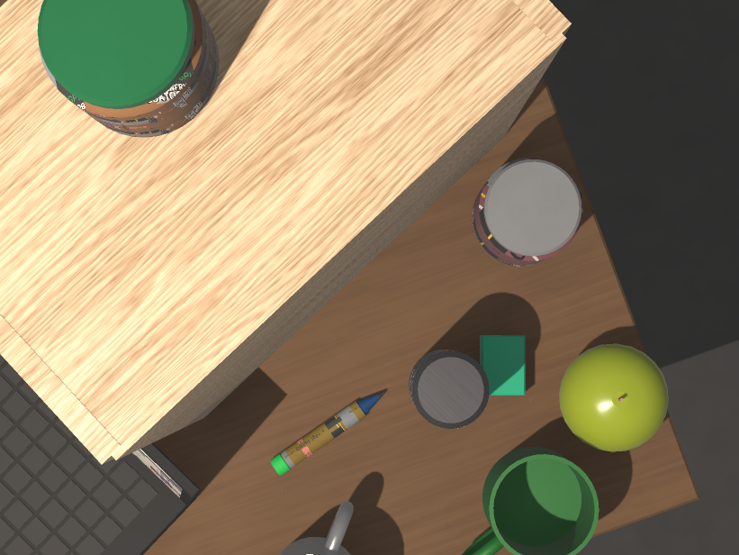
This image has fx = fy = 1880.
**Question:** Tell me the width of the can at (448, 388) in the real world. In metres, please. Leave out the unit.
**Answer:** 0.05

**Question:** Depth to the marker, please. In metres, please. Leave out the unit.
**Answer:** 1.4

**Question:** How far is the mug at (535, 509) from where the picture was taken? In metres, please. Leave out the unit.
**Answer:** 1.4

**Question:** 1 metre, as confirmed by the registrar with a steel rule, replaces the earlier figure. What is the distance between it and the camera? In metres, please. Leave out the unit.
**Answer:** 1

